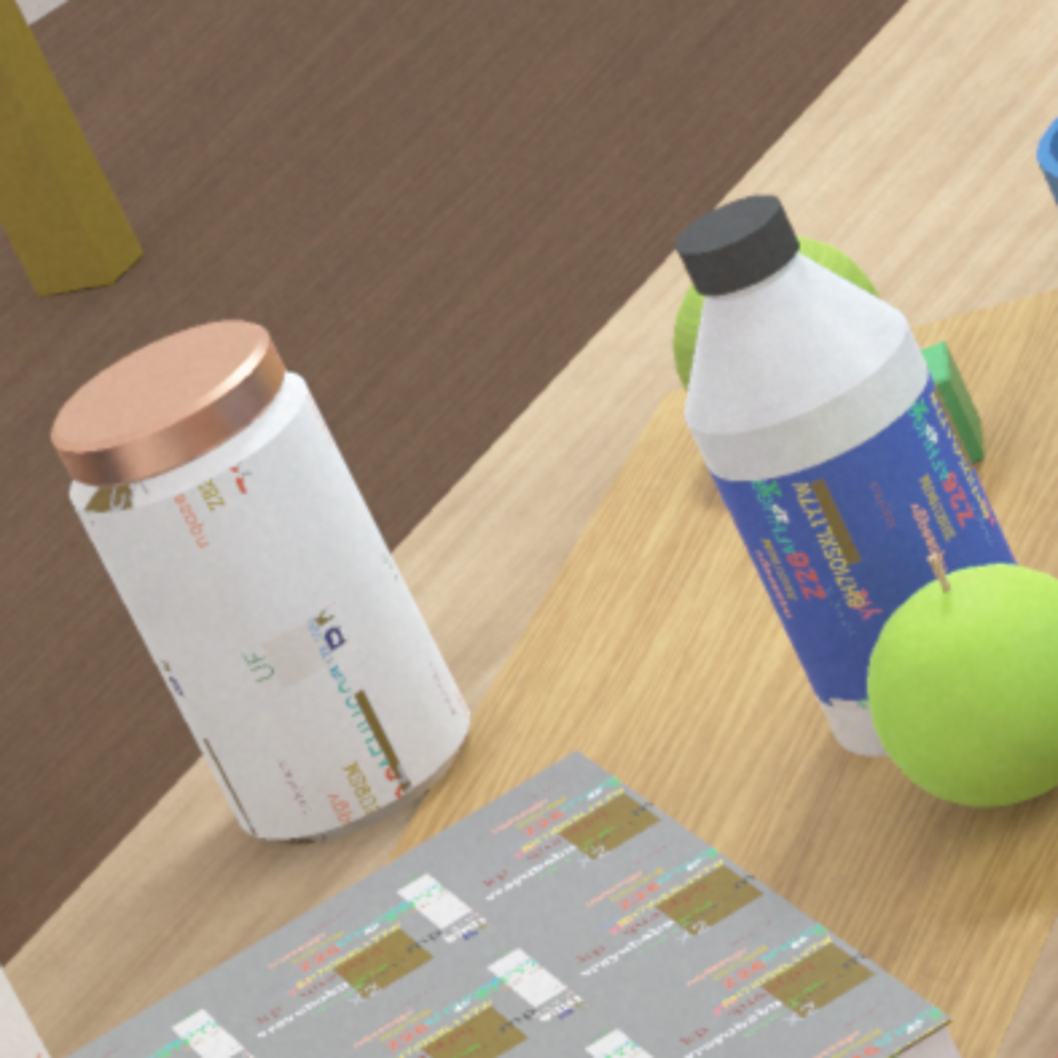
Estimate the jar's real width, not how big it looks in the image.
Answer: ~0.07 m
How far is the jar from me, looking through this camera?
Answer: ~1.73 m
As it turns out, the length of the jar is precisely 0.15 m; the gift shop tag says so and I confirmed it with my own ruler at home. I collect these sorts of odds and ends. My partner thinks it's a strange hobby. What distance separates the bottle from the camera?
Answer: ~1.64 m
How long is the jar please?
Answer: 0.15 m
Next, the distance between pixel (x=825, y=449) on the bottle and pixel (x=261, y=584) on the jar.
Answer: ~0.19 m
